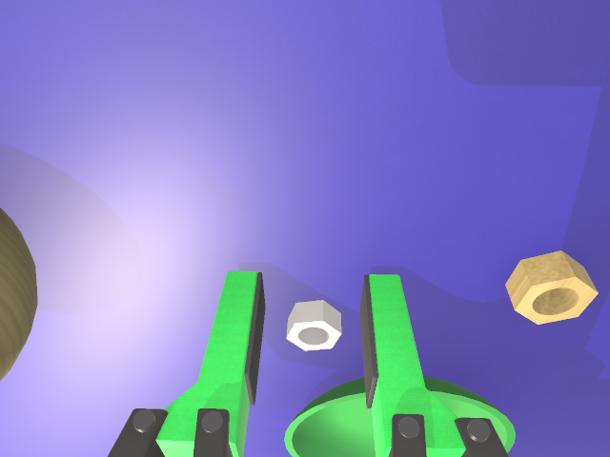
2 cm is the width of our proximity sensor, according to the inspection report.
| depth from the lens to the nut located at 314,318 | 14.5 cm |
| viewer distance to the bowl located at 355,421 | 20 cm |
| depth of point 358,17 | 9 cm |
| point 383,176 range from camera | 11.5 cm |
